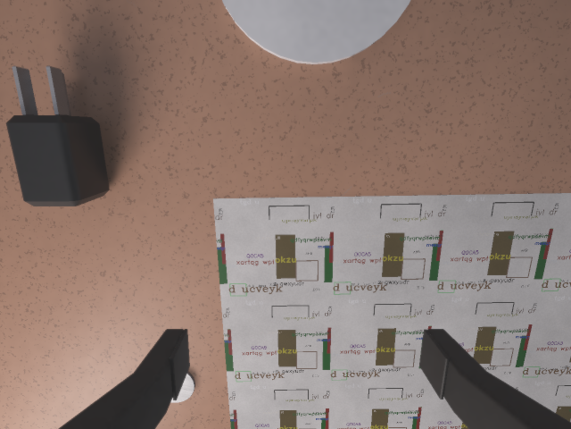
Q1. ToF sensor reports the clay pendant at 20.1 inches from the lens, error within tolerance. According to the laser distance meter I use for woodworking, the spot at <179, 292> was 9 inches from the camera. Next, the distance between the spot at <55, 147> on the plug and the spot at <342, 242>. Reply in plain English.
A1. It comes to 6.9 inches.

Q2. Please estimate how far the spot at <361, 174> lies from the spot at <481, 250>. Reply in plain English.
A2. 4 inches

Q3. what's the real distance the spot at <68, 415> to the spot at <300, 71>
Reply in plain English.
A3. Straight line: 12.5 inches.

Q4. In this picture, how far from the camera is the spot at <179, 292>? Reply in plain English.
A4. It's 9 inches away.

